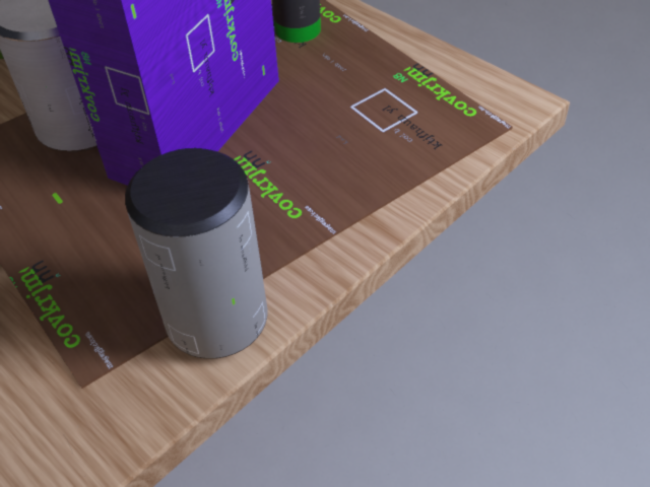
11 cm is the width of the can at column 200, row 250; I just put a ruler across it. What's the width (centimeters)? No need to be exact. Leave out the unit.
11
